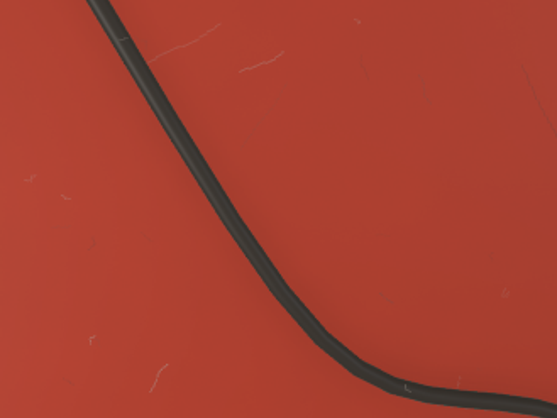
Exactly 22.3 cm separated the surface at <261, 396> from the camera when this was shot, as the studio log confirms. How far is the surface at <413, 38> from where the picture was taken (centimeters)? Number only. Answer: 20.7
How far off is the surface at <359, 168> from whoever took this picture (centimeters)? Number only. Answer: 21.2
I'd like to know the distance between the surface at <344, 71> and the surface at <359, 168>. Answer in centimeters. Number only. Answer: 2.2
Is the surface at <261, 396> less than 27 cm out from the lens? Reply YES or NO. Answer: YES
